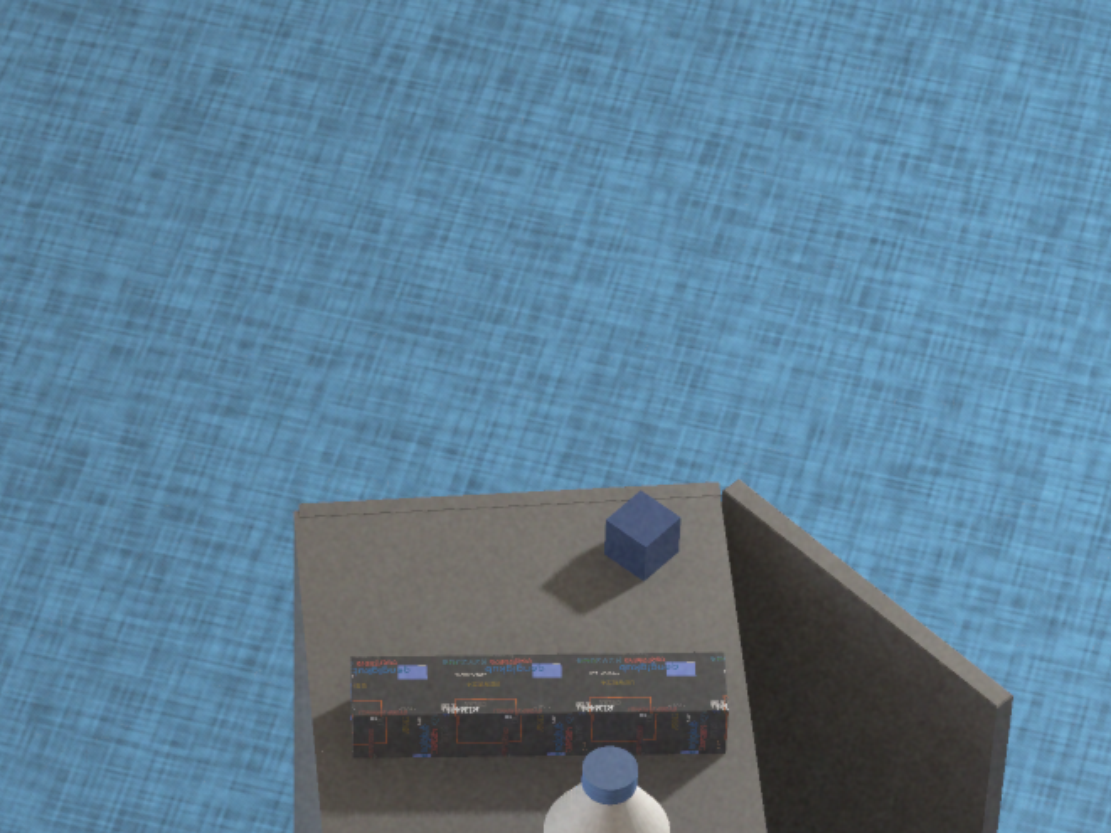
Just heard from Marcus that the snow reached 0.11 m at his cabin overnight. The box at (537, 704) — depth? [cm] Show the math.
Physical size: about 21.3 cm
Edges: (352, 707), (728, 702)
Apparent size = sqrt((728 - 352)^2 + (707 - 702)^2) = 376 px
Focal length: about 7390 px
Distance from the camera = focal length * physical size / apparent size = 7390 * 21.3 / 376 = 418.6 cm
